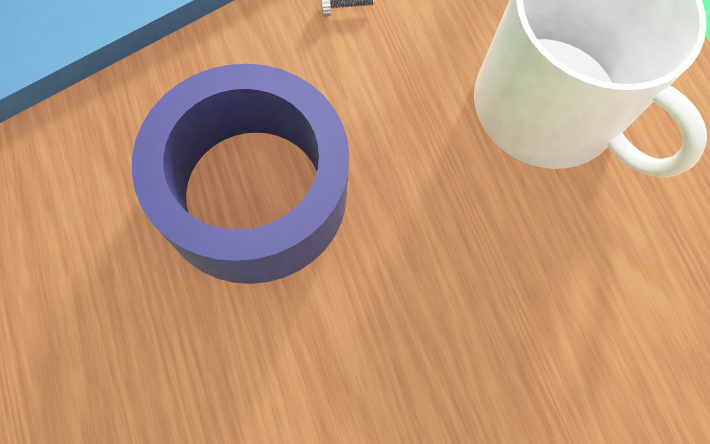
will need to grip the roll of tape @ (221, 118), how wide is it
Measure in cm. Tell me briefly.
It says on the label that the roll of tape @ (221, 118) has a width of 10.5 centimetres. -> Edge to edge, the roll of tape @ (221, 118) spans 10.5 centimetres.
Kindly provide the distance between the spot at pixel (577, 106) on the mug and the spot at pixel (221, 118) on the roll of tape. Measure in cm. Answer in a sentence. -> Going straight from the spot at pixel (577, 106) on the mug to the spot at pixel (221, 118) on the roll of tape covers 18.5 centimetres.
